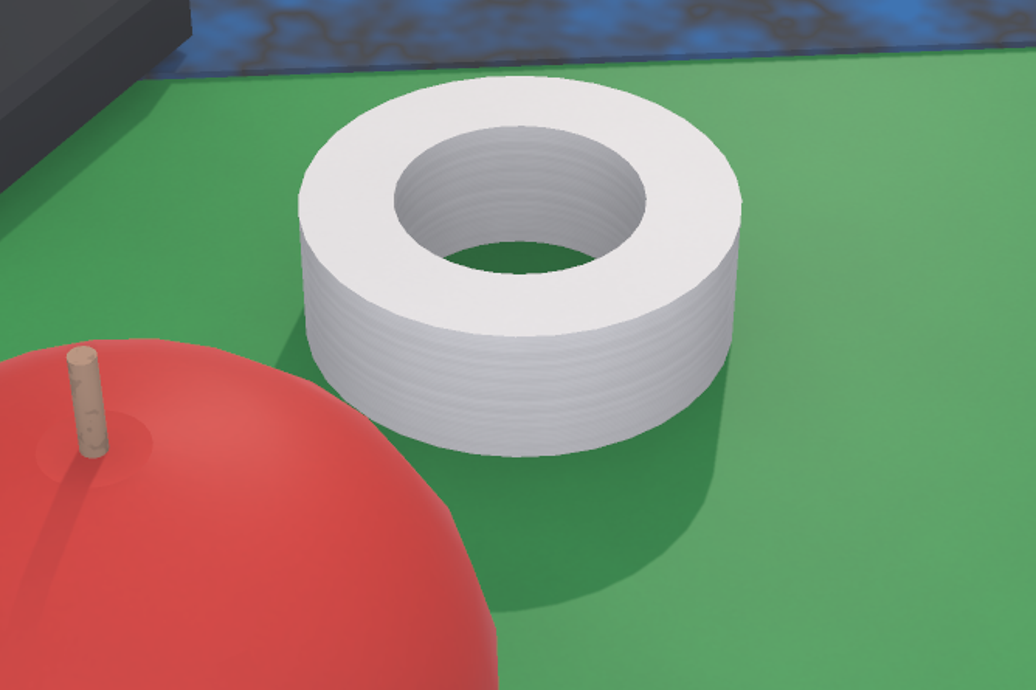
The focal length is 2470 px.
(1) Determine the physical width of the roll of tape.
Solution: About 53 mm across.
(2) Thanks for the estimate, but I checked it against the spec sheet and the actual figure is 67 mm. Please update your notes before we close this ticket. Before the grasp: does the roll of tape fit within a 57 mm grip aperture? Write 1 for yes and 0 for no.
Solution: 0
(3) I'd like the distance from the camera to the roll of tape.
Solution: It's 365 mm away.
